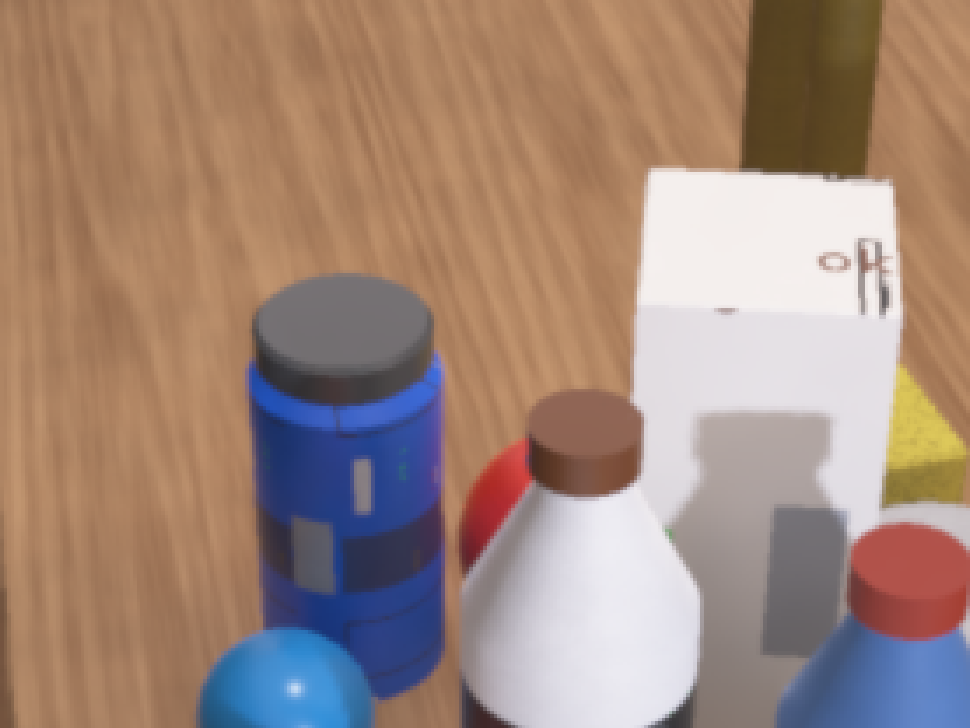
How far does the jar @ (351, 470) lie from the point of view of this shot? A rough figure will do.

77 centimetres

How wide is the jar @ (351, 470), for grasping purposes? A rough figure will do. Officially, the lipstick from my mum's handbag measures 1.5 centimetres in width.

6 centimetres

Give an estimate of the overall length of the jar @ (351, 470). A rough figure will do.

13 centimetres

